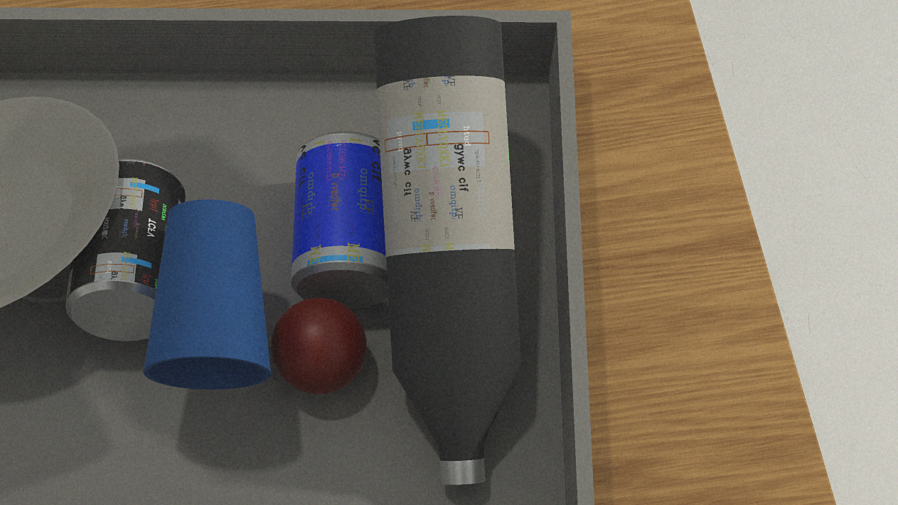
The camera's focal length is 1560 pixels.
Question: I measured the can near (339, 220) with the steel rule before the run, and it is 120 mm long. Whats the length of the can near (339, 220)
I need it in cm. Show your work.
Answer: Actual size = 12.0 cm (as stated)
There's nothing to calculate: the length is 12.0 cm.
